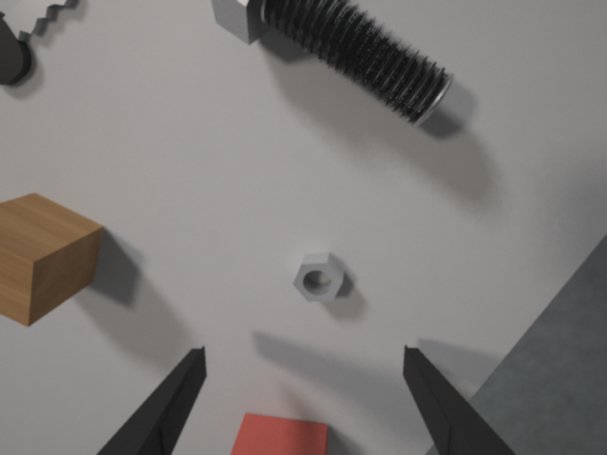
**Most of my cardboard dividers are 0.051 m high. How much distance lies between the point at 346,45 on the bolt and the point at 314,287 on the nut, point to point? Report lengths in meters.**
Roughly 0.081 m.

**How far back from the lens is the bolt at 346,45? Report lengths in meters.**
Roughly 0.078 m.

